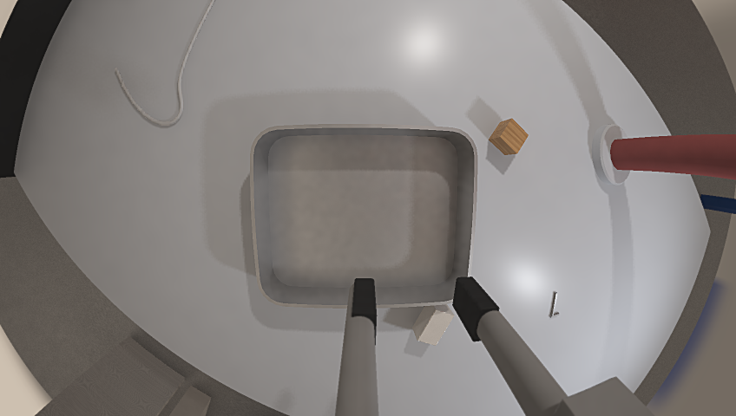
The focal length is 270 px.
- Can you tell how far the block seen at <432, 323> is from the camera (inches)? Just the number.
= 10.8
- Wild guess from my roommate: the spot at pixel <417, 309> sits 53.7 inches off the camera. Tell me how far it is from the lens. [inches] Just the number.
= 12
